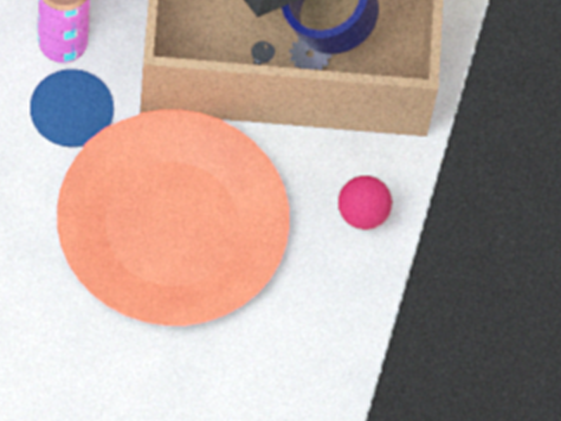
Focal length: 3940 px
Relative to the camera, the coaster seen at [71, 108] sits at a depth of 4.1m.
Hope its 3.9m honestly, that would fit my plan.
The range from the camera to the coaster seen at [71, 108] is 4.1m.
